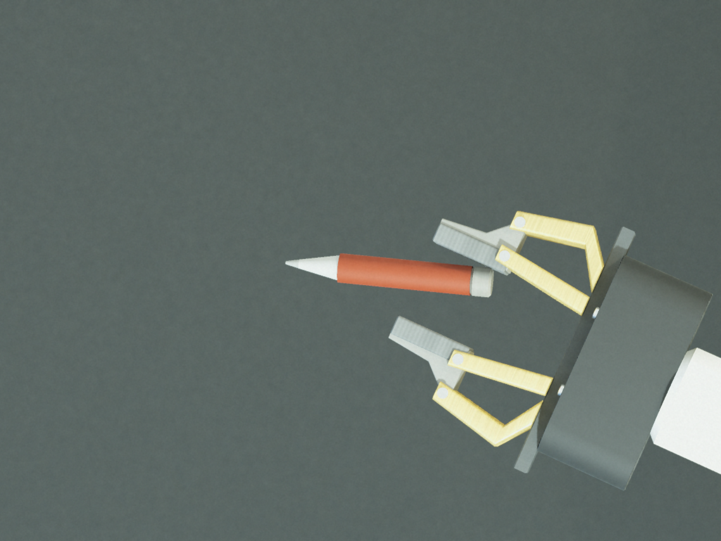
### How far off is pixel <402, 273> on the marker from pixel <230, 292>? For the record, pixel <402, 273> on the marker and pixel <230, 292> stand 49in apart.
49in.

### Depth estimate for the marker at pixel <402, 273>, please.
46.7in.

